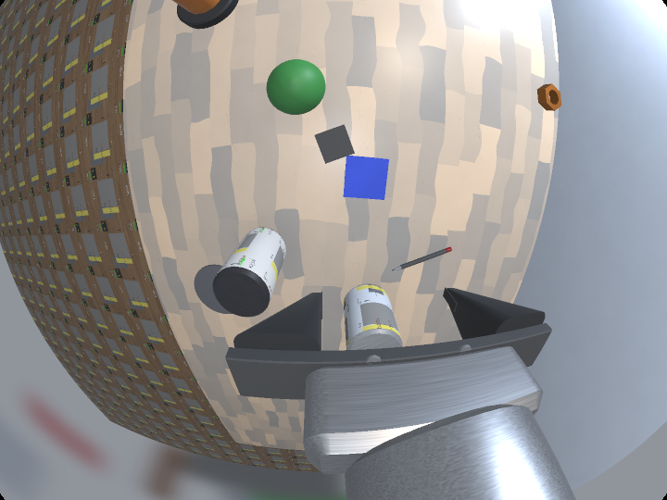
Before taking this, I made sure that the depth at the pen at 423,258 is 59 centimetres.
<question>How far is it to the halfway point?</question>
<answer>That would be 29.5 centimetres.</answer>
